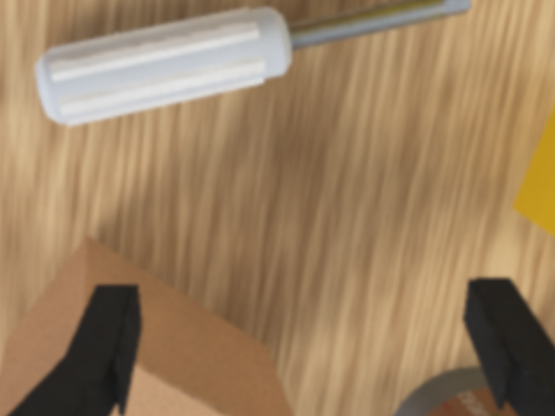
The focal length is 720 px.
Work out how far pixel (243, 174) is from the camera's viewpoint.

10.2 inches

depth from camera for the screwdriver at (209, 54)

8.5 inches

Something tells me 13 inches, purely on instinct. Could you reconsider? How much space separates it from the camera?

8.5 inches

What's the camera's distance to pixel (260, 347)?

11 inches

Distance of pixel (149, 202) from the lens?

10 inches

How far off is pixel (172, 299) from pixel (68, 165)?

2.3 inches

